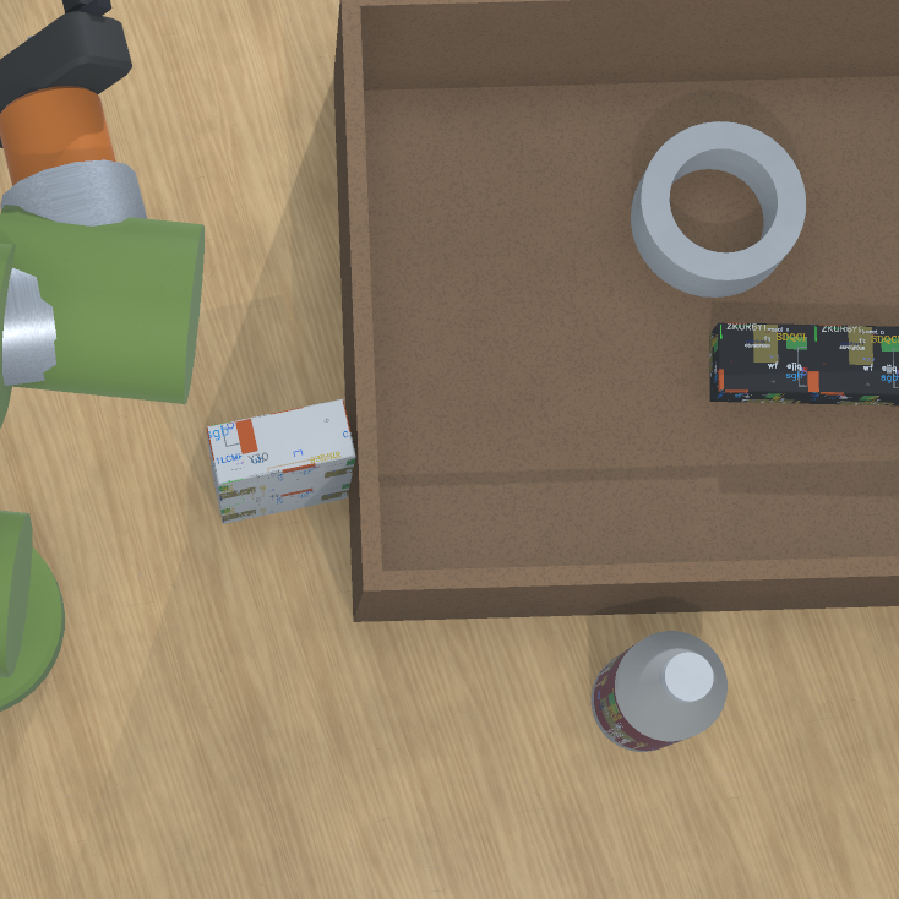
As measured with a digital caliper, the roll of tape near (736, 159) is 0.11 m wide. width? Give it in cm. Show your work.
Real size = 11.0 cm (as stated)
There's nothing to calculate: the width is 11.0 cm.
